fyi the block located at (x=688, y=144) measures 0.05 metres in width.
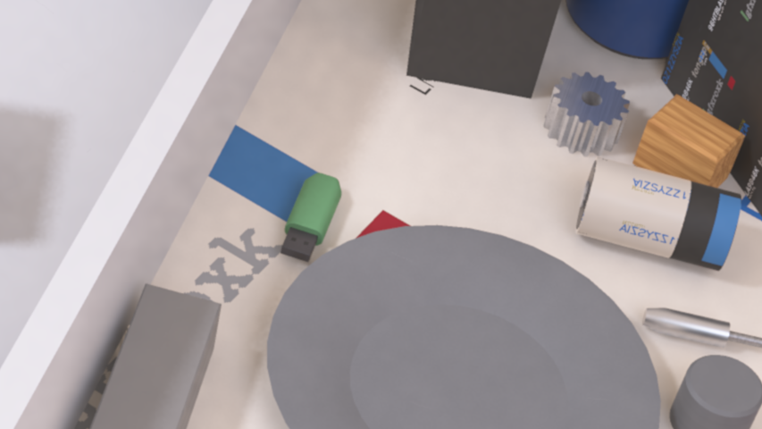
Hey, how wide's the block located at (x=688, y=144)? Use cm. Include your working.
Actual span = 5.0 cm (as stated)
No estimate is needed, so the answer is 5.0 cm.
